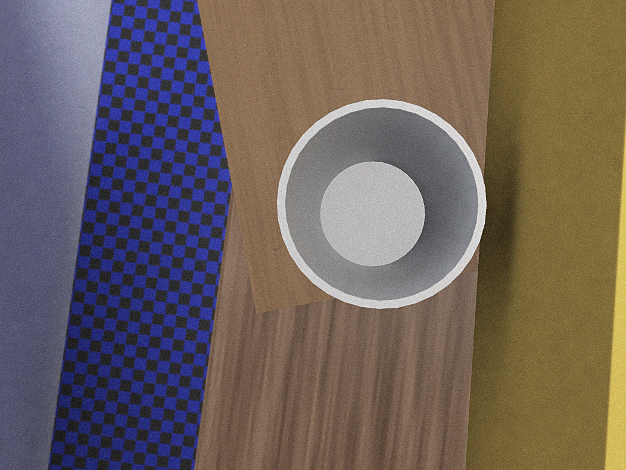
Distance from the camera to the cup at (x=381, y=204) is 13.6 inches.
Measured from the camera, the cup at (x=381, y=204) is 13.6 inches away.
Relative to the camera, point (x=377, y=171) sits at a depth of 13.6 inches.
